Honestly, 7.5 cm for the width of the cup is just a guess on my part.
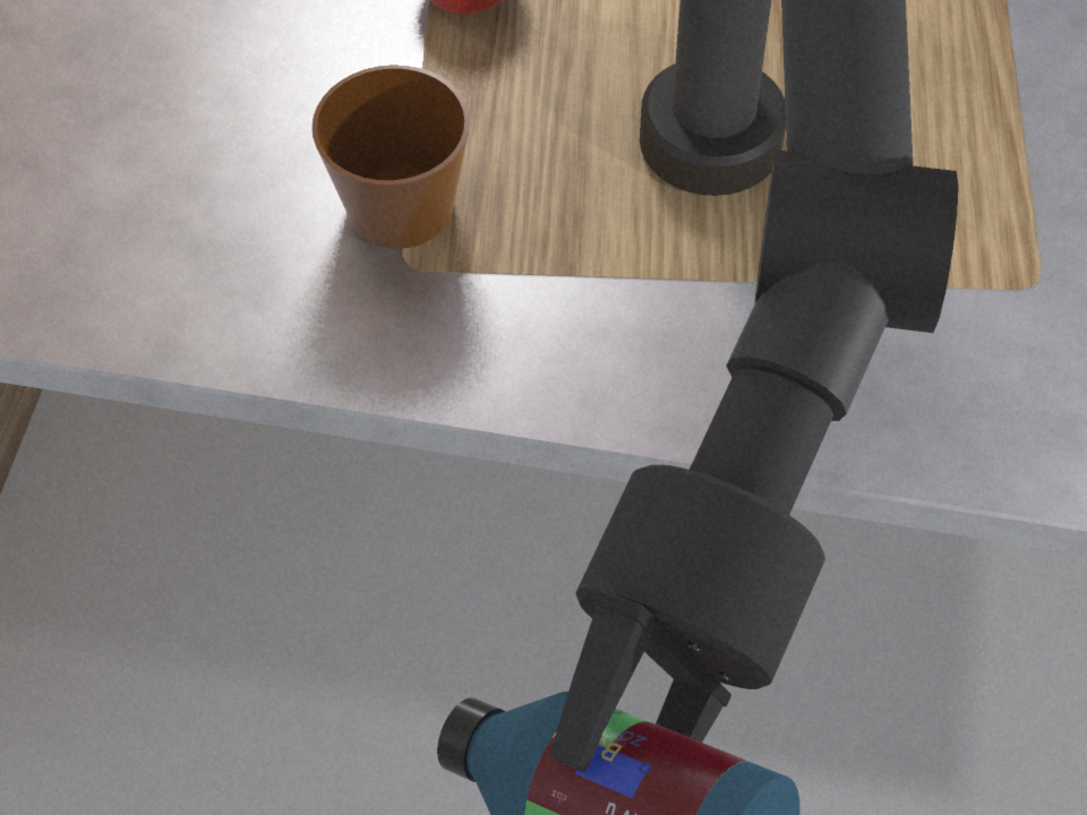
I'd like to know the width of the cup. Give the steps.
Depth ≈ 102.7 cm
Edges: (314, 139), (459, 168)
Span in the image = √((459 − 314)² + (168 − 139)²) = 148 px
Focal length ≈ 1820 px
True span = depth × span in the image ÷ focal length = 102.7 × 148 ÷ 1820 = 8.4 cm
